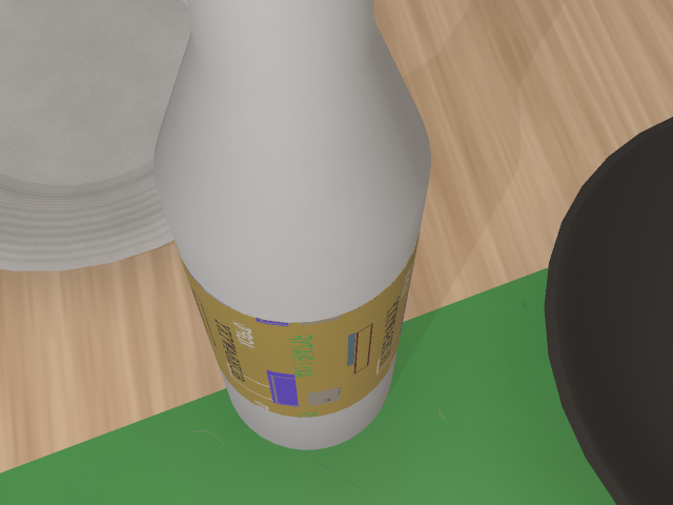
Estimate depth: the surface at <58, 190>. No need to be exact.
roughly 13 inches

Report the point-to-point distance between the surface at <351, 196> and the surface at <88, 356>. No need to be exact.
roughly 7 inches

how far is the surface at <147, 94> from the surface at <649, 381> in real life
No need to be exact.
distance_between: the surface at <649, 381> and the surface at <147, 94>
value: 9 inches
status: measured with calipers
9 inches

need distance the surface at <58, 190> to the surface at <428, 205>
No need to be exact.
roughly 6 inches

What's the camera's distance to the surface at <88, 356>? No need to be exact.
roughly 12 inches

